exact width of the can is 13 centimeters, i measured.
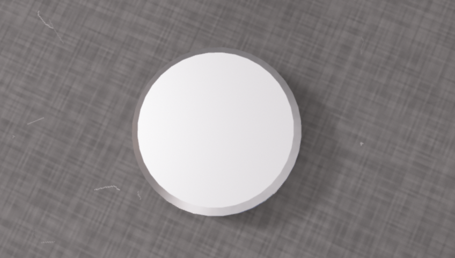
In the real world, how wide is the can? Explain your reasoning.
True span = 13.0 cm (given)
No estimate is needed, so the answer is 13.0 cm.
